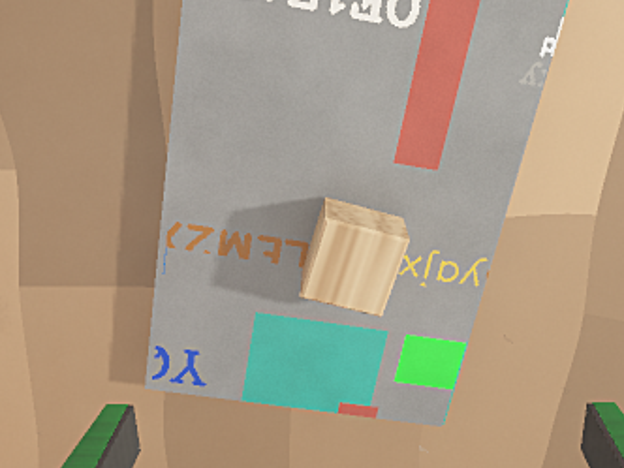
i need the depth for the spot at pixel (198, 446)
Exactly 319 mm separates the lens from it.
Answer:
It's 319 mm, as stated.
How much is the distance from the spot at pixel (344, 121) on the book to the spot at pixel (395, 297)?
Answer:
Straight line: 84 mm.
